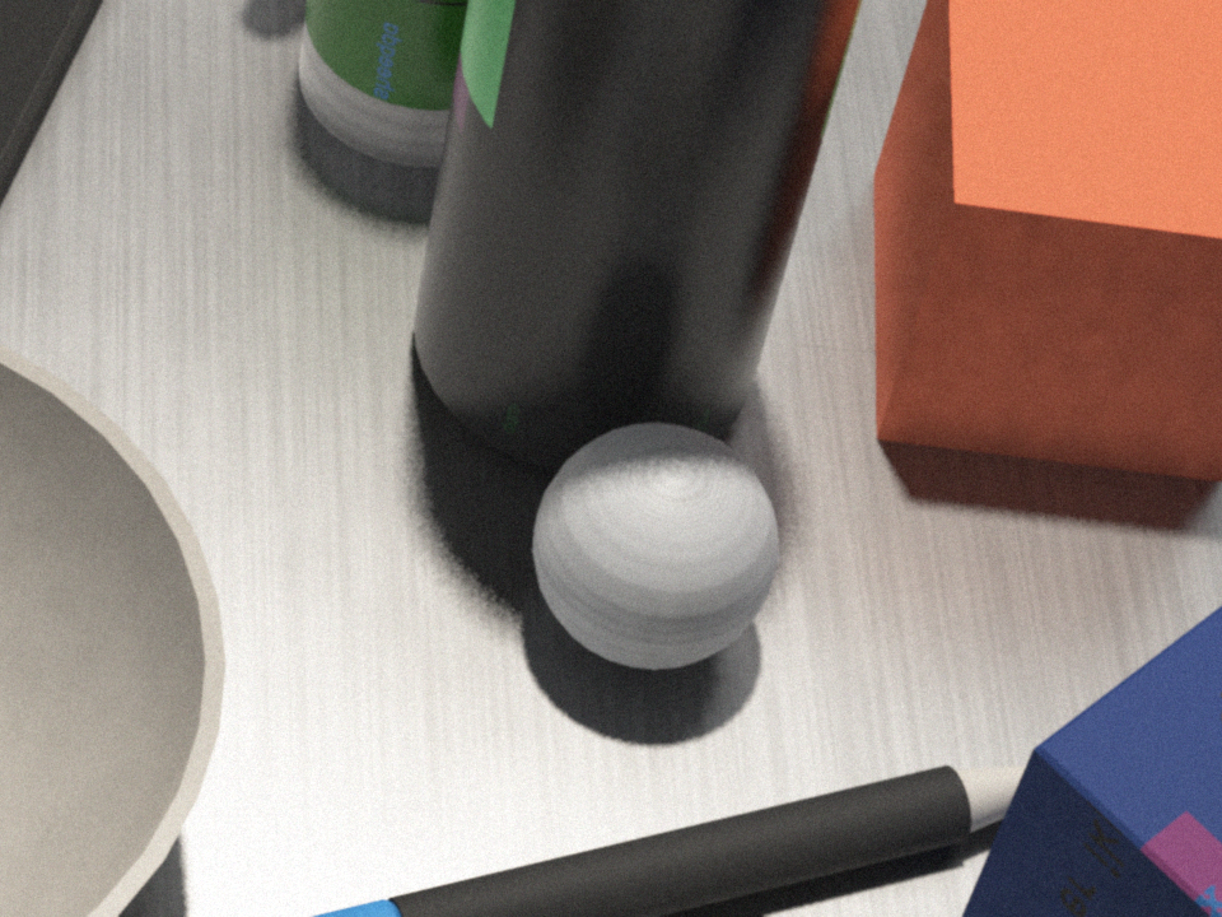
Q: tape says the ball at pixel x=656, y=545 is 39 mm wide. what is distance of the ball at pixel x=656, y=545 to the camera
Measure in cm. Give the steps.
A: Real size ≈ 3.9 cm (given)
Edges: (533, 545), (777, 545)
Size in the image = 777 - 533 = 244 px
Focal length ≈ 3780 px
Depth = focal length * real size / size in the image = 3780 * 3.9 / 244 = 60.4 cm
